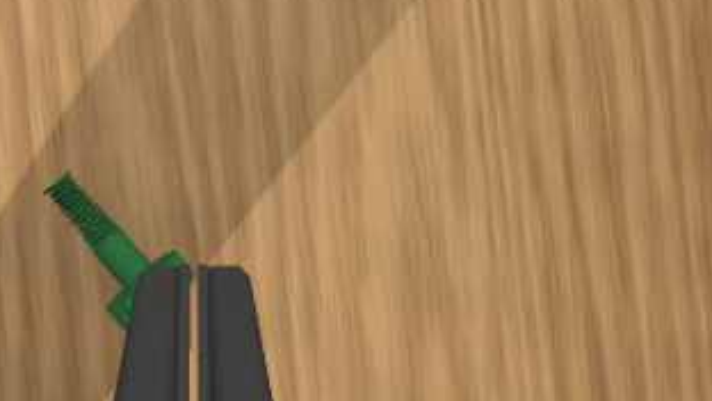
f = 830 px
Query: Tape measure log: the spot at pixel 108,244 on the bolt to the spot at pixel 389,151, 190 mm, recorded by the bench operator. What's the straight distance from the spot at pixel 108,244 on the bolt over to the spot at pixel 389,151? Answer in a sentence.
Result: Measured point to point, the spot at pixel 108,244 on the bolt and the spot at pixel 389,151 are 190 mm apart.
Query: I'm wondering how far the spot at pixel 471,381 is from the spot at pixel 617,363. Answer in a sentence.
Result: A straight line from the spot at pixel 617,363 to the spot at pixel 471,381 would be 102 mm long.
